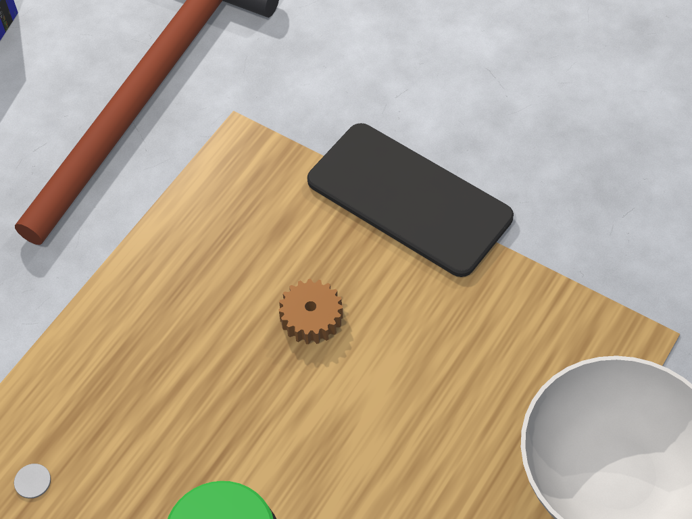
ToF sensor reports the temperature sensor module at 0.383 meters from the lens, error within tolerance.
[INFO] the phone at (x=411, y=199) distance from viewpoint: 0.987 meters.
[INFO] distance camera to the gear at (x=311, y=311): 0.927 meters.
